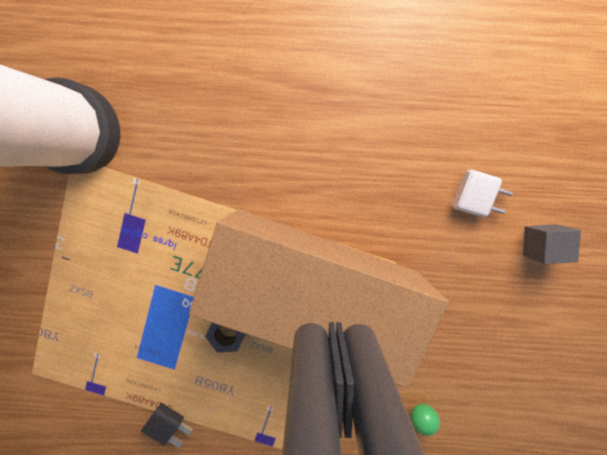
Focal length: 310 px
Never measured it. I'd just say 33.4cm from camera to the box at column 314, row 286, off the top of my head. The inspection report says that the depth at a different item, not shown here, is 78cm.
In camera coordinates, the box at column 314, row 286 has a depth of 25.6cm.
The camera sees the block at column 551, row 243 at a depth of 29.6cm.
